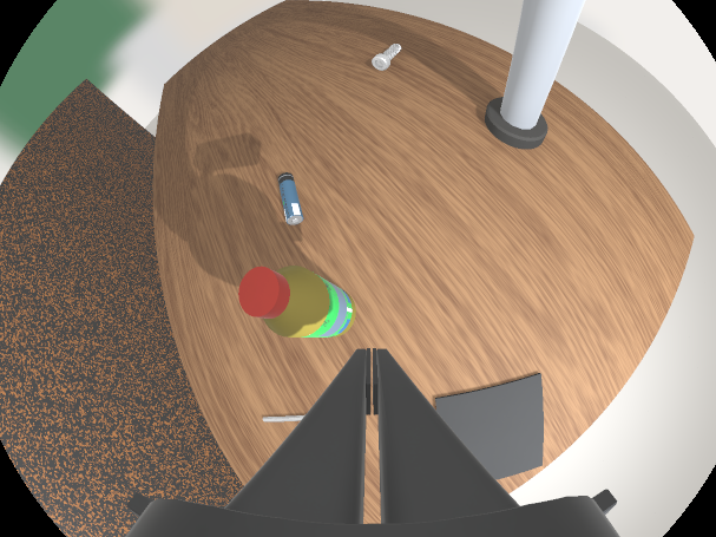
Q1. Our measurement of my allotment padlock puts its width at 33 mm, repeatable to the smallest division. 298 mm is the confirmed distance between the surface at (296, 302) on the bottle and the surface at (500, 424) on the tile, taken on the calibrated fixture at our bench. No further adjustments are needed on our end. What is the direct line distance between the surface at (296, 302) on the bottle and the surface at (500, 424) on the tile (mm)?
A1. 298 mm

